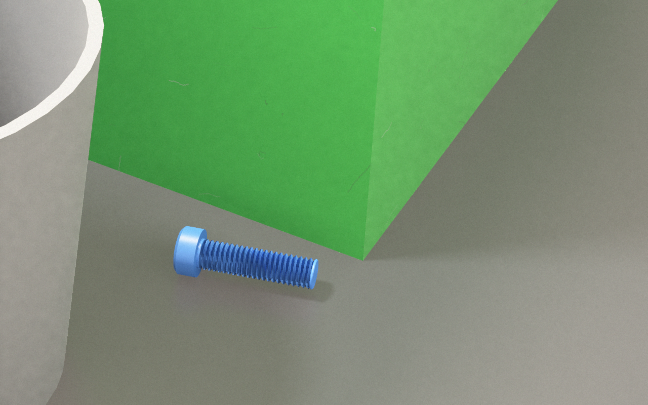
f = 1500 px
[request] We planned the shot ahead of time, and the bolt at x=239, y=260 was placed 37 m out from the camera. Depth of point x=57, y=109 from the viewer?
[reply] ~28.1 centimeters
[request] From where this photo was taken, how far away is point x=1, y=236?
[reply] ~28.9 centimeters
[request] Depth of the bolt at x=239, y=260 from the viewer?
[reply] That 37 m doesn't fit this picture. I'd estimate 37.4 centimeters.
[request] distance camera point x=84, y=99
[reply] ~29.2 centimeters
